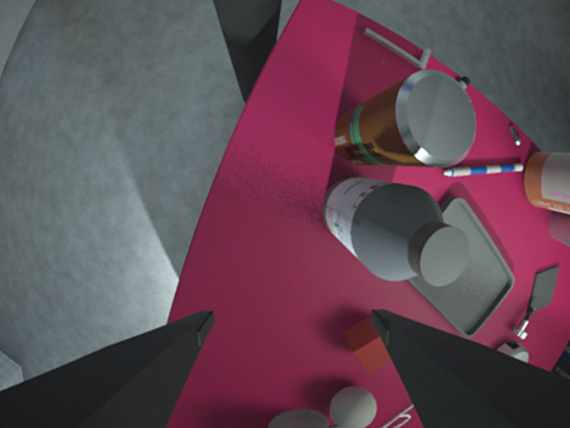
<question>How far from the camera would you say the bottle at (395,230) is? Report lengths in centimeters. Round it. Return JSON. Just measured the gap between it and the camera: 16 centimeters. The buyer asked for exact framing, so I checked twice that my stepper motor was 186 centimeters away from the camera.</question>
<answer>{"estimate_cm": 16}</answer>
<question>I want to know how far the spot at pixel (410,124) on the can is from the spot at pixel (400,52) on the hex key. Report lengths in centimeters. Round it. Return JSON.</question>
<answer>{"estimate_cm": 19}</answer>
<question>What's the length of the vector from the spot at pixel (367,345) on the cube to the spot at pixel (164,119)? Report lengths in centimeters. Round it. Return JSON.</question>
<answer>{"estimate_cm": 98}</answer>
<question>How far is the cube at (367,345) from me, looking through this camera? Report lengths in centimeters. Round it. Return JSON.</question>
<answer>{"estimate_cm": 28}</answer>
